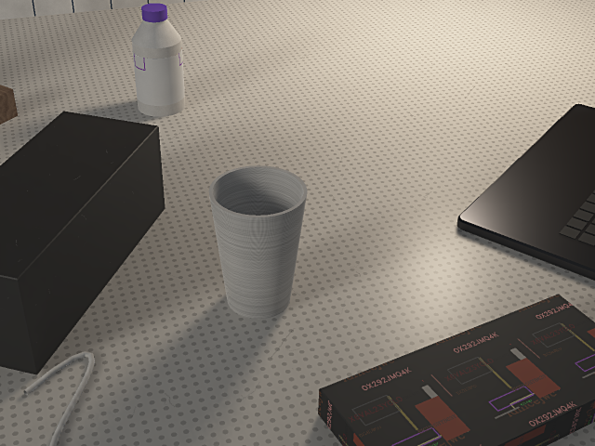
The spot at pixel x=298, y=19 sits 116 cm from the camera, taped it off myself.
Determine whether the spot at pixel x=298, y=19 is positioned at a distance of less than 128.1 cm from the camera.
yep
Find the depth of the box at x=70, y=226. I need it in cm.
approx. 59.1 cm
